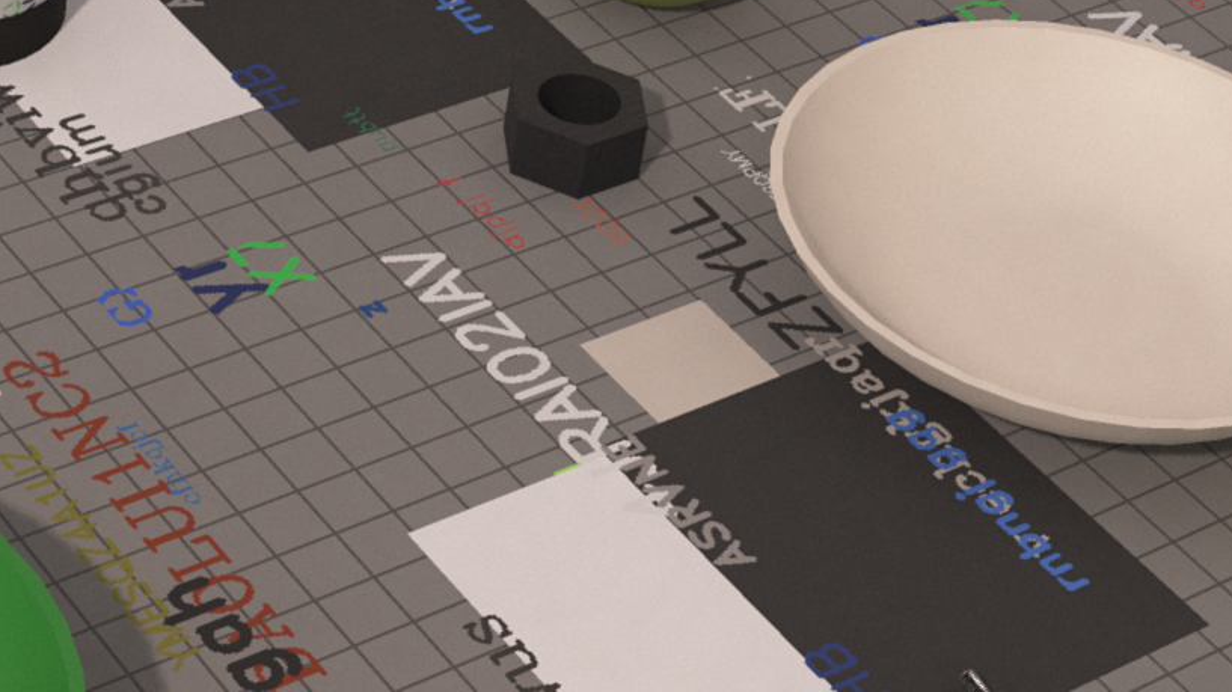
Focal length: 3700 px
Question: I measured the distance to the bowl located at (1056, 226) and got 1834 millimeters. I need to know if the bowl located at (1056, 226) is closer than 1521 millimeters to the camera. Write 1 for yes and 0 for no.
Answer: 0

